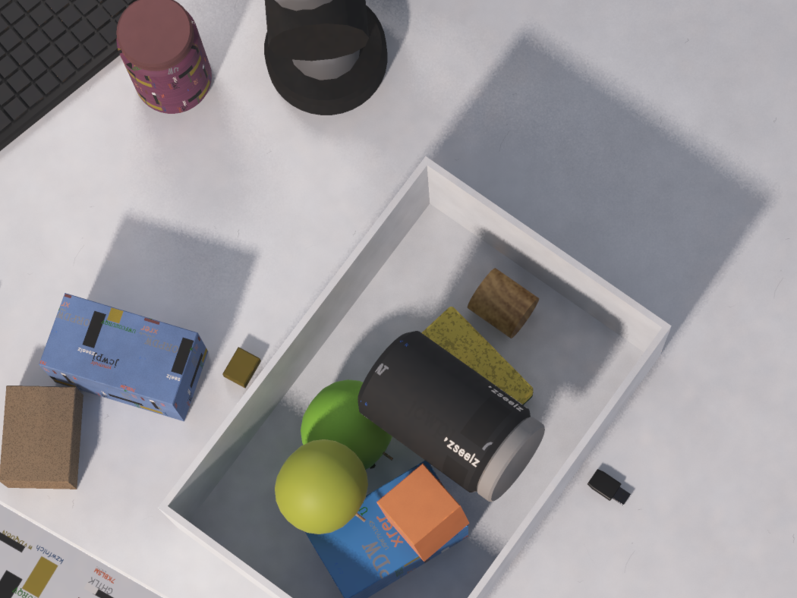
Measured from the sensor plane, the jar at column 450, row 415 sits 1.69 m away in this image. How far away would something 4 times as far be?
6.76 m.
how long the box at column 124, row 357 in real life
0.13 m.
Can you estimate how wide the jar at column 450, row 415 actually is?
0.08 m.
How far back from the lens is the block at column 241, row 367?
1.84 m.
